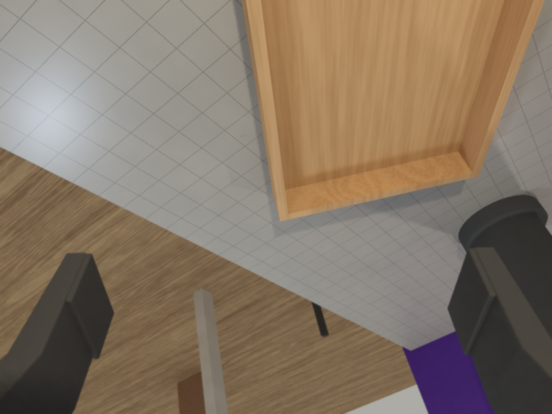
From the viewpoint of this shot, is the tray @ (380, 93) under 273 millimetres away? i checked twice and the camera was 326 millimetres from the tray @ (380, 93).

no

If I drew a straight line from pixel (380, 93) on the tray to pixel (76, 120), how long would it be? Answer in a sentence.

The segment joining pixel (380, 93) on the tray and pixel (76, 120) has a length of 206 millimetres.

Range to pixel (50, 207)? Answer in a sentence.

The distance from the camera to pixel (50, 207) is 1661 millimetres.

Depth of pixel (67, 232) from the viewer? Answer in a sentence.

The camera is separated from pixel (67, 232) by 1784 millimetres.

